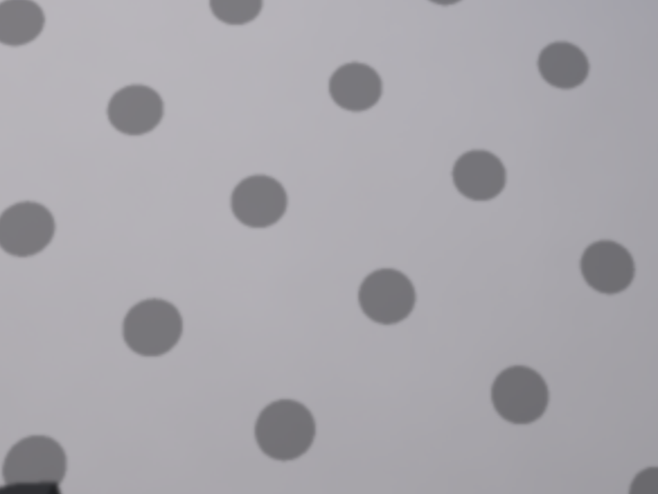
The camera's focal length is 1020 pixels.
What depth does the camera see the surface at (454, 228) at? 0.274 m
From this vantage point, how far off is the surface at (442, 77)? 0.286 m
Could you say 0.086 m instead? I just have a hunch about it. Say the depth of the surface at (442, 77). 0.286 m
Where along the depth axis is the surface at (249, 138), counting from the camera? 0.28 m
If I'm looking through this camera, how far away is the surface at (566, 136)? 0.282 m
